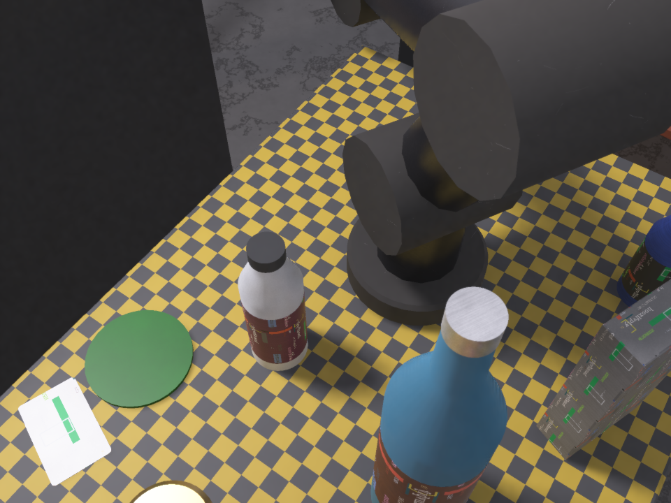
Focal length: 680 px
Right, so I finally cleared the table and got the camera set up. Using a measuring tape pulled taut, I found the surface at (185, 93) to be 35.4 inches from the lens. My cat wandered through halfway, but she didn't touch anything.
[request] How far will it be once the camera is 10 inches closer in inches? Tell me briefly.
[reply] Going by the figure you gave, it's 25.4 inches.
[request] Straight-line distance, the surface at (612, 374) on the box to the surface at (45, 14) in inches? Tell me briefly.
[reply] 23.5 inches
